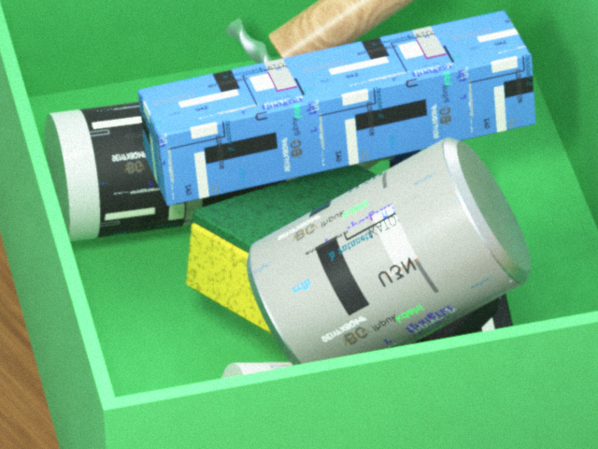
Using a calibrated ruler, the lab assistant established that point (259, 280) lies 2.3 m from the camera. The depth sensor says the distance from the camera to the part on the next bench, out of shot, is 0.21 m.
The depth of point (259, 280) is 2.3 m.
